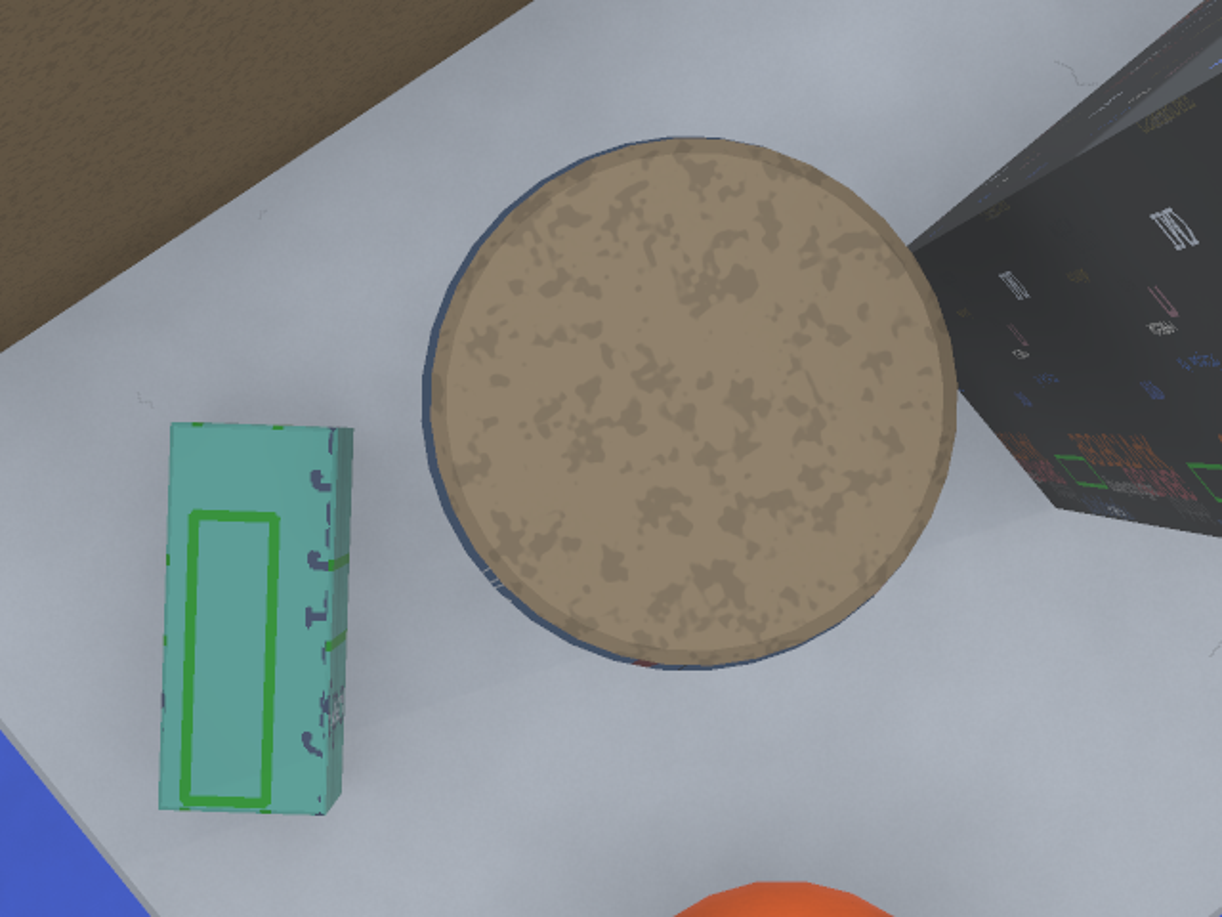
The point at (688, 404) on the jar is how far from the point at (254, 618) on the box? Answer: about 15 centimeters
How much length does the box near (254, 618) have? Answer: about 6.9 centimeters
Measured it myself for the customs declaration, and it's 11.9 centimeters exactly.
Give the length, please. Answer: 11.9 centimeters
